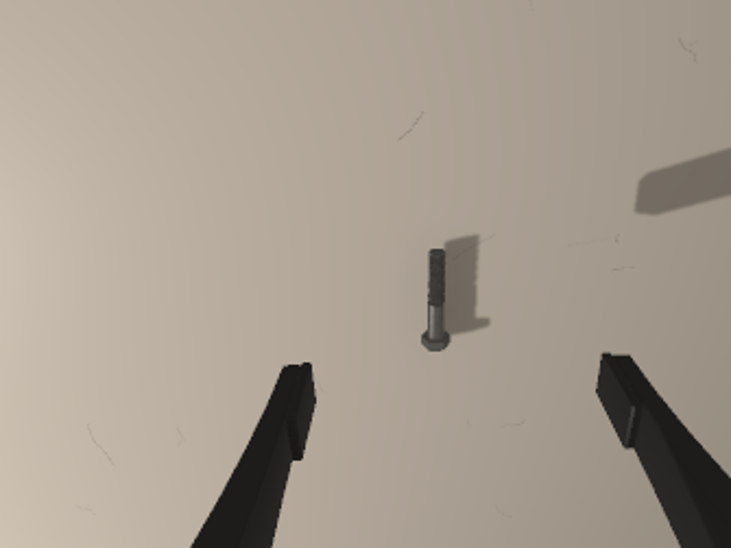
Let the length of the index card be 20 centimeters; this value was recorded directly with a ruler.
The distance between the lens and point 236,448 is 22 centimeters.
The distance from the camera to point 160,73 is 16 centimeters.
